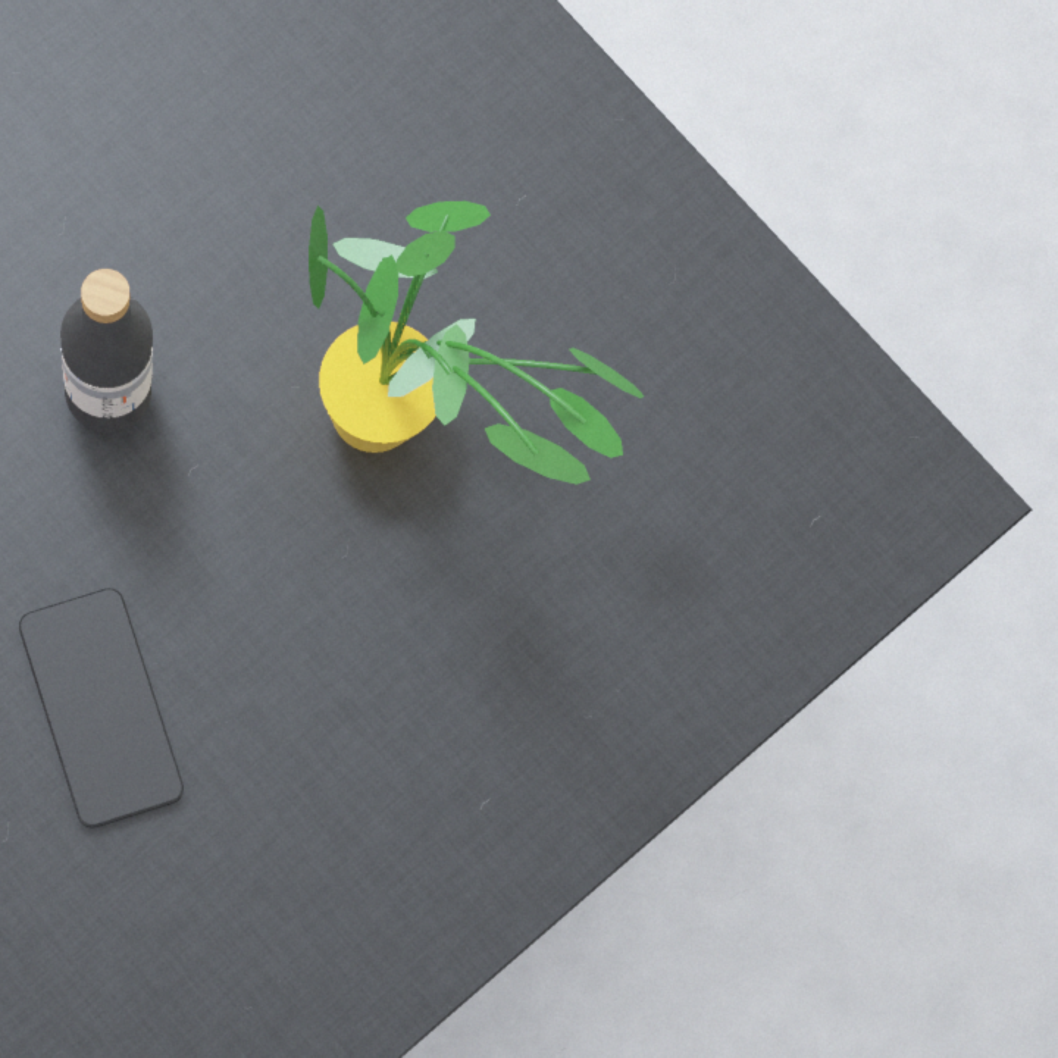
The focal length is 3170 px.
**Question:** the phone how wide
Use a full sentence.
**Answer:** The span of the phone from edge to edge is 7 cm.

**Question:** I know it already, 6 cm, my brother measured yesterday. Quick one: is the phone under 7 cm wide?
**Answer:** yep

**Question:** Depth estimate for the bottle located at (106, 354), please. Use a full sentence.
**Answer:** In camera coordinates, the bottle located at (106, 354) has a depth of 166 cm.

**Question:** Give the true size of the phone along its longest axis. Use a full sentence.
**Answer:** The true length of the phone, not its pixel size, is 12 cm.

